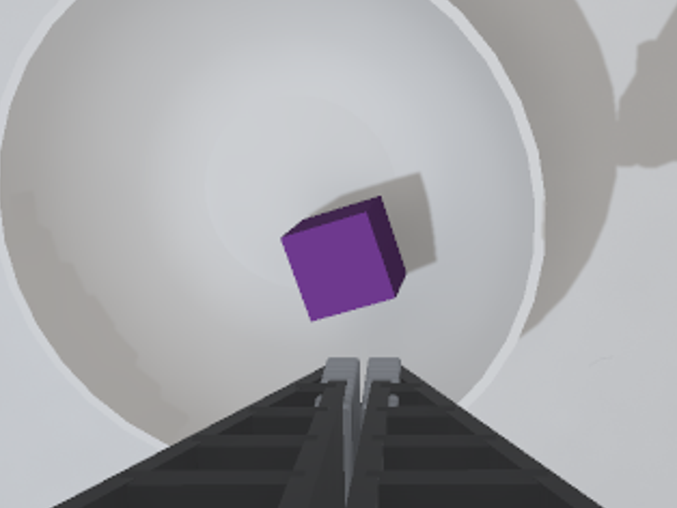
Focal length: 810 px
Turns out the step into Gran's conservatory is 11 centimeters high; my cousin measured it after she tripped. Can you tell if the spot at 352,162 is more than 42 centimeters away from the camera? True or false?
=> false
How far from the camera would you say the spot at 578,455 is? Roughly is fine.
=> Roughly 29 centimeters from the viewpoint.
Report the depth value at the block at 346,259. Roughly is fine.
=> About 25 centimeters from the camera.
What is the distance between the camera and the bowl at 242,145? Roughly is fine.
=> It's roughly 28 centimeters from the lens.
